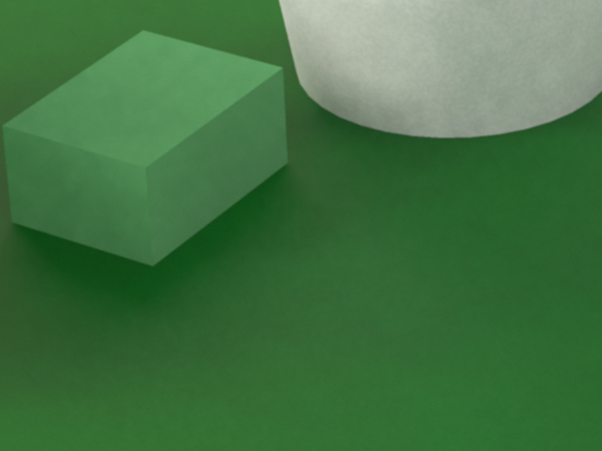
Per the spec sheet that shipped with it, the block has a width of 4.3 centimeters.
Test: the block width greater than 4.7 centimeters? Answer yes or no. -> no
